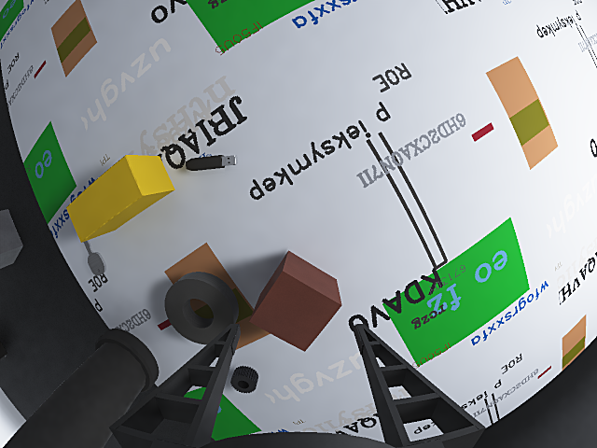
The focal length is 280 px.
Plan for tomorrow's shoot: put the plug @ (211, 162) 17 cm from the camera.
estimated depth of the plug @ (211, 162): 22 cm
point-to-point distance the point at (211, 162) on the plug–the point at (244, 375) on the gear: 21 cm
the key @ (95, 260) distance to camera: 26 cm
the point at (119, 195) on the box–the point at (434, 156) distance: 26 cm
